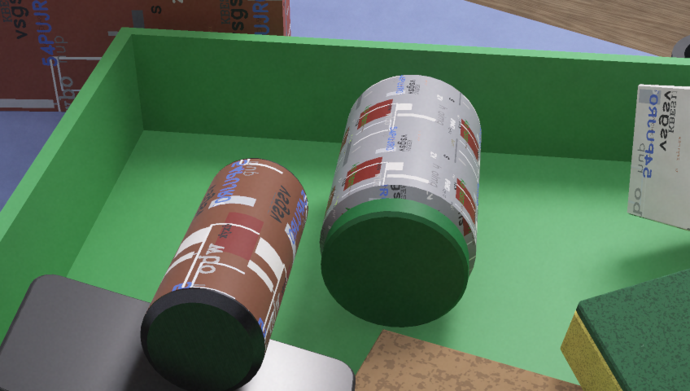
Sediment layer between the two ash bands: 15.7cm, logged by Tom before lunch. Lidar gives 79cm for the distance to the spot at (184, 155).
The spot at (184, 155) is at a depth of 79cm.
